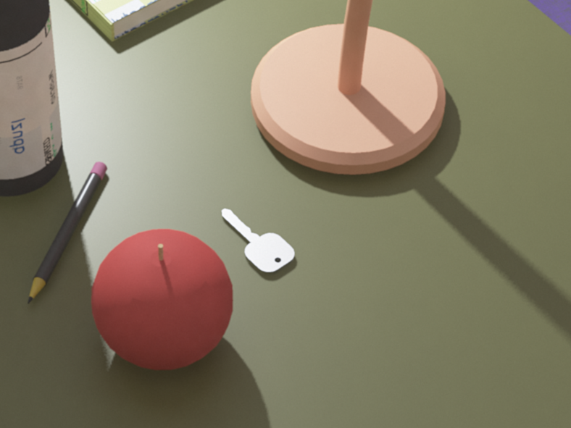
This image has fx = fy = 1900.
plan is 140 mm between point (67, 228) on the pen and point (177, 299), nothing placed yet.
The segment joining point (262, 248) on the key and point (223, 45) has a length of 163 mm.
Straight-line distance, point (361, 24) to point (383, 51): 70 mm.
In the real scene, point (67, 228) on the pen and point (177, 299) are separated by 123 mm, point to point.
